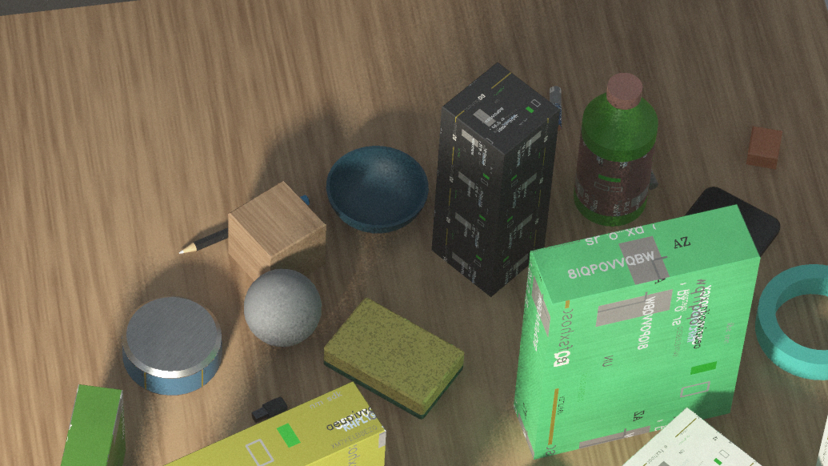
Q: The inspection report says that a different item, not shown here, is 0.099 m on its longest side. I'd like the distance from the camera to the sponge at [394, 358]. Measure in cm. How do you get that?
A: Physical size ≈ 10.6 cm
Opposite edges: (340, 328), (446, 387)
Size in pixels = √((446 − 340)² + (387 − 328)²) = 121 px
Focal length ≈ 3670 px
Depth = focal length × physical size ÷ size in pixels = 3670 × 10.6 ÷ 121 = 321.5 cm
